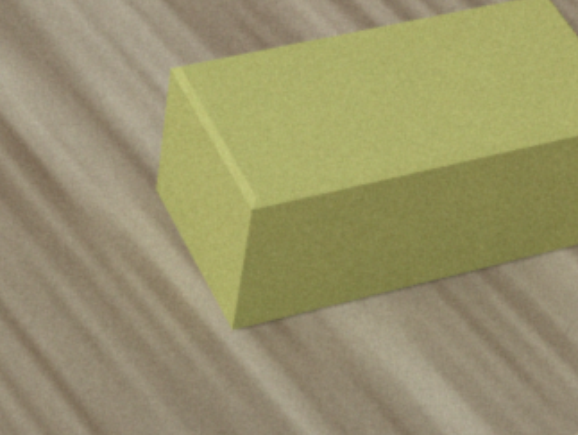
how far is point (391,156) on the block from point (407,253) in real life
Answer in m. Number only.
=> 0.016
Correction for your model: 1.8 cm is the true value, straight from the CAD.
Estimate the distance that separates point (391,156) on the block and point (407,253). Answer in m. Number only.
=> 0.018
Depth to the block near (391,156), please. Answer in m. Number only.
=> 0.292
